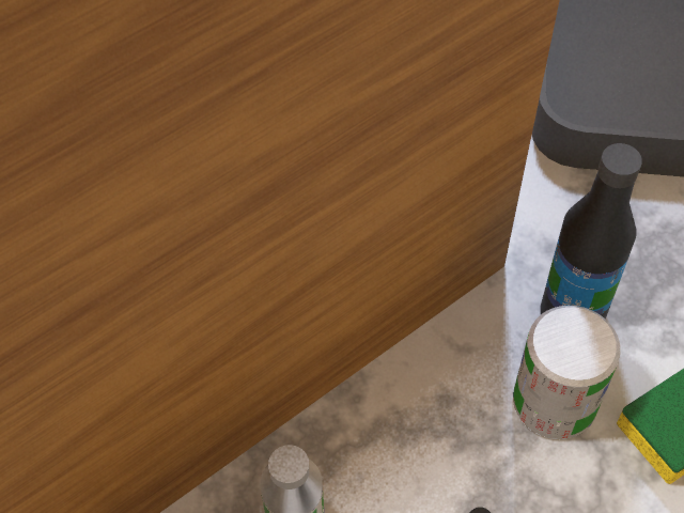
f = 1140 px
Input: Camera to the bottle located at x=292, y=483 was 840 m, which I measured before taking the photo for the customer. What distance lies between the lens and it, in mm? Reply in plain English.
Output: About 835 mm, going by the photo. Is 840 m a typo?
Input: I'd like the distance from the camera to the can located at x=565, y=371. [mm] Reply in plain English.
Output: Looks like 895 mm.
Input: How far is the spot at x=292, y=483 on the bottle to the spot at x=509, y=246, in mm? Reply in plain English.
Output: Around 368 mm.
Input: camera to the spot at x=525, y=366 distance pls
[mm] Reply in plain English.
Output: Roughly 929 mm from the viewpoint.
